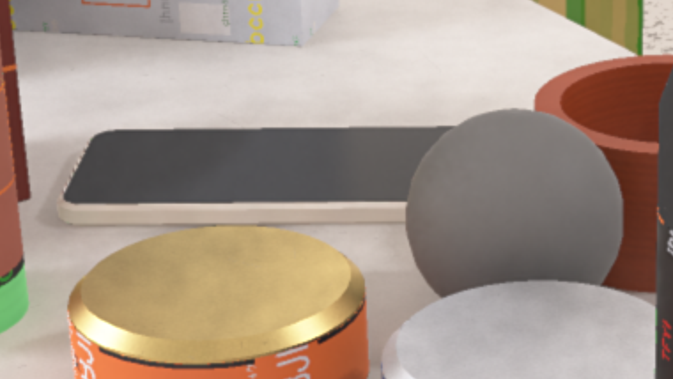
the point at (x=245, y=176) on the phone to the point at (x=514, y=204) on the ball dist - 16.3 centimetres.
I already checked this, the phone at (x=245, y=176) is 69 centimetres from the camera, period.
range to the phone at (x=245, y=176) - 69 centimetres.
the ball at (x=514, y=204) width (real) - 5.9 centimetres.
